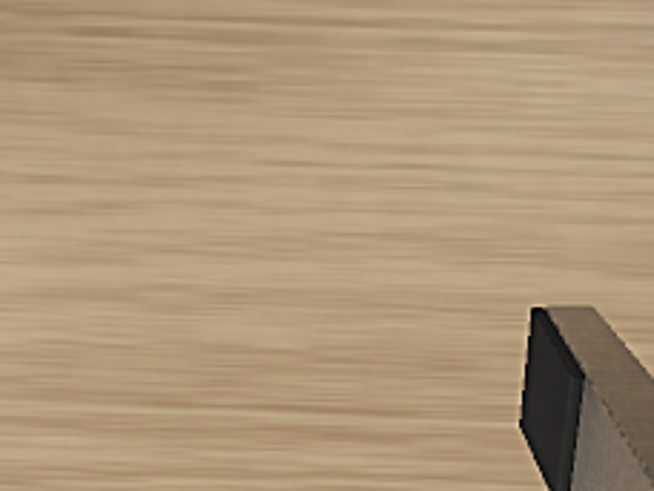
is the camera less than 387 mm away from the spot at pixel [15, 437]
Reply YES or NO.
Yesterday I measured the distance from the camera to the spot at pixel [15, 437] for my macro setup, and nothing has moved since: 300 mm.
YES
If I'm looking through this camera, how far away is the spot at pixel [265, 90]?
261 mm
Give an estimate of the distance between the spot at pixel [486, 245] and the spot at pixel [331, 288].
41 mm
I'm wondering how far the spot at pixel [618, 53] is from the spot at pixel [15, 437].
188 mm
